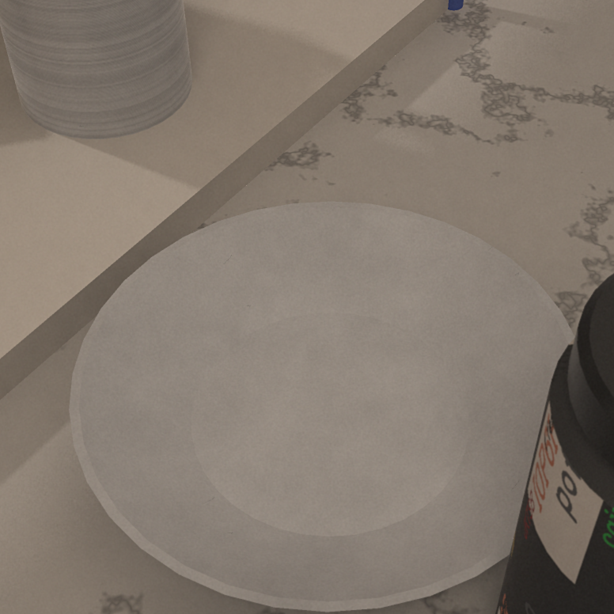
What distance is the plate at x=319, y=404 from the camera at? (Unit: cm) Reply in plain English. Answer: The camera is separated from the plate at x=319, y=404 by 36.1 cm.
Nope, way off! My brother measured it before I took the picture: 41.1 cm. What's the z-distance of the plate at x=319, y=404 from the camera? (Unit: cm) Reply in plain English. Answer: The plate at x=319, y=404 sits 41.1 cm from the camera.
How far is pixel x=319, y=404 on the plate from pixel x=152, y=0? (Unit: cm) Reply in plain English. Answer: From pixel x=319, y=404 on the plate to pixel x=152, y=0 it is 18.6 cm.
